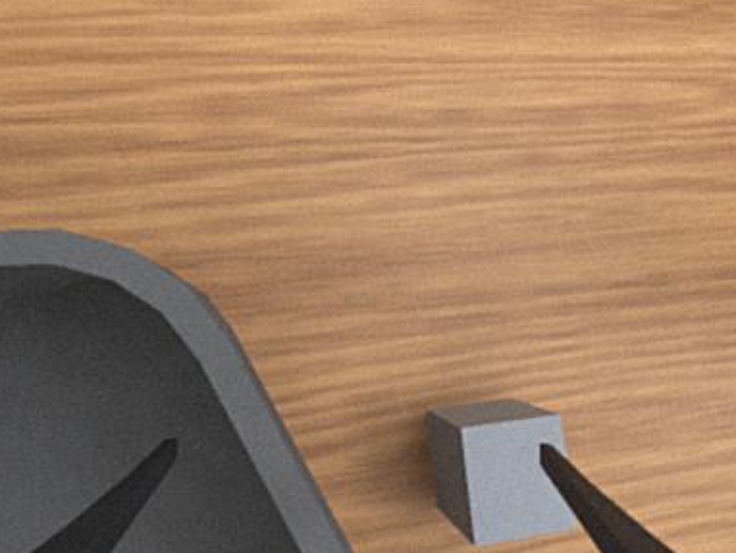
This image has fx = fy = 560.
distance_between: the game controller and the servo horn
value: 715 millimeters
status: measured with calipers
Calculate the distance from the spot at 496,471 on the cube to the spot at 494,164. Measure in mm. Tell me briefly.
104 millimeters or so.
